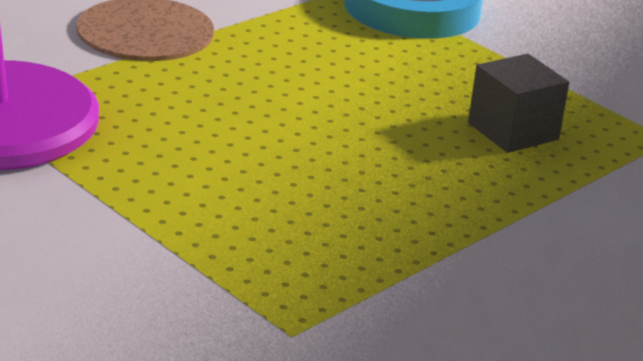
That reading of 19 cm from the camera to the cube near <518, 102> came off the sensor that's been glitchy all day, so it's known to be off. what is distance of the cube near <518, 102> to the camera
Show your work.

True size: about 6.6 cm
Edge pixels: (471, 96), (564, 110)
Apparent size = sqrt((564 - 471)^2 + (110 - 96)^2) = 94 px
Focal length: about 1500 px
Distance = focal length * true size / apparent size = 1500 * 6.6 / 94 = 105.3 cm
